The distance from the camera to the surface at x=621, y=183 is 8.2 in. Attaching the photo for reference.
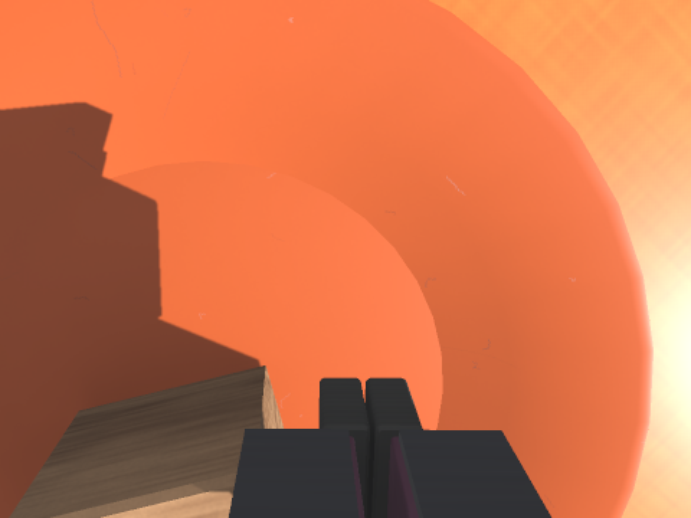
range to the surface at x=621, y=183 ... 8.2 in
